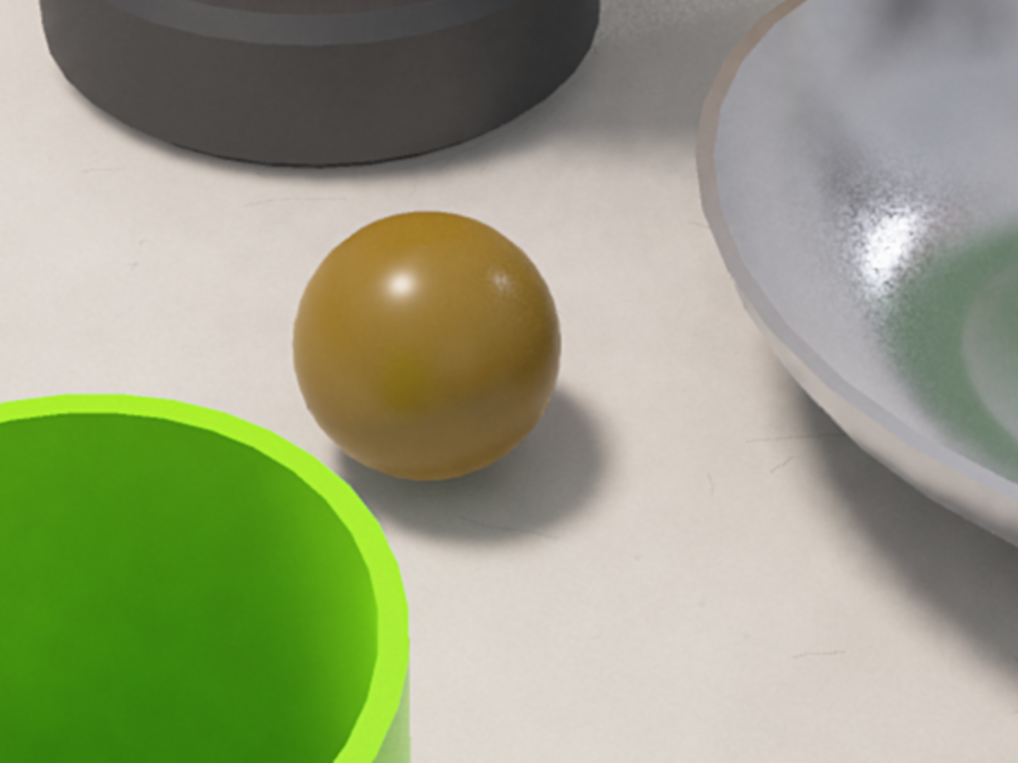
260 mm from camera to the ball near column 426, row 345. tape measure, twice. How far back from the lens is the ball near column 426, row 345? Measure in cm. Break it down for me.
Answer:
Depth ≈ 26.0 cm (as stated)
Answer: 26.0 cm
